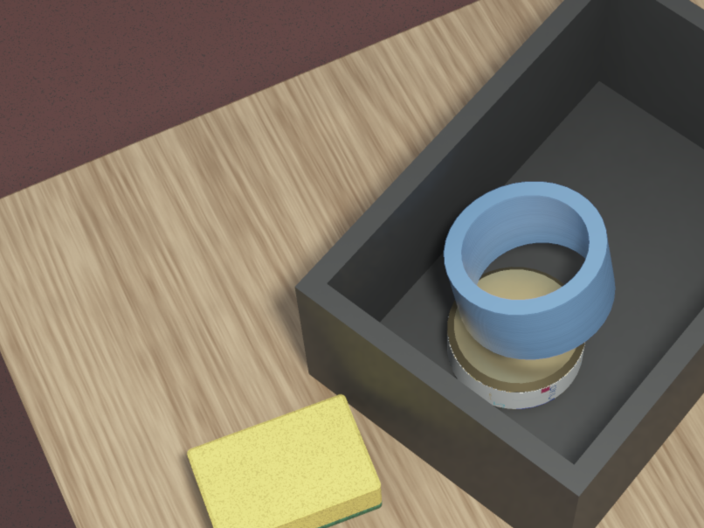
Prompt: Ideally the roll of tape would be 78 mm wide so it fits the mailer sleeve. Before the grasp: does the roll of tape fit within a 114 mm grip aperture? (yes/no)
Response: yes

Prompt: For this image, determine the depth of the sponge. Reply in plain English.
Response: I'd say 1028 mm.

